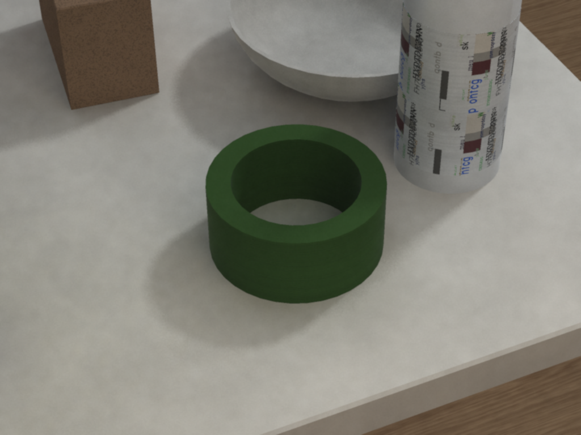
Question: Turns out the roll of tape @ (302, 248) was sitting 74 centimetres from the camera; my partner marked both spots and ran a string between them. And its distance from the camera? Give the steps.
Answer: Distance from the camera ≈ 74.0 cm (your figure)
No estimate is needed, so the answer is 74.0 cm.
